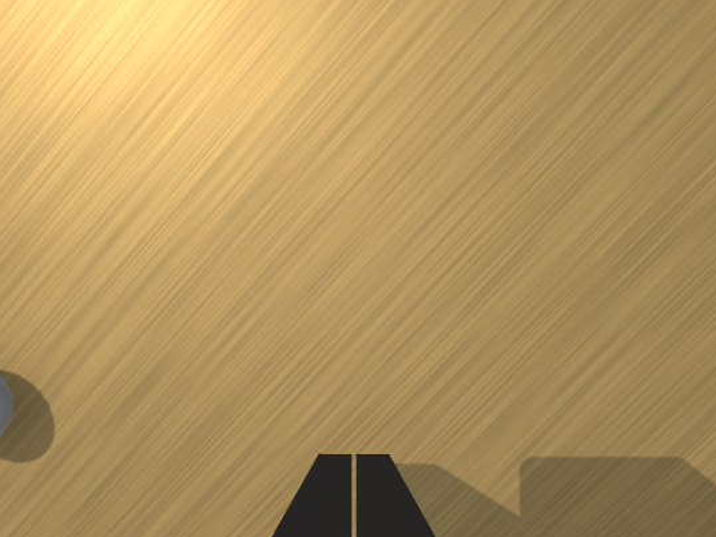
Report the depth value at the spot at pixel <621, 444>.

144 millimeters

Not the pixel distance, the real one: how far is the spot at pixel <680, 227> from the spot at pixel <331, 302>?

92 millimeters

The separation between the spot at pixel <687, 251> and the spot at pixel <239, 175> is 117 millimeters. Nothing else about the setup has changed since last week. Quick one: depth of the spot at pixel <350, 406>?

141 millimeters

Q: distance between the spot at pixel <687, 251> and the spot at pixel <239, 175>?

117 millimeters

